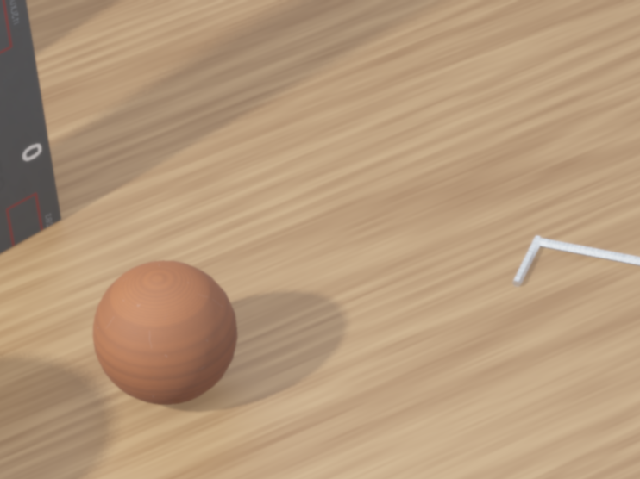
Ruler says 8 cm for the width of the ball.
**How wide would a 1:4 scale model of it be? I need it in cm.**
2 cm

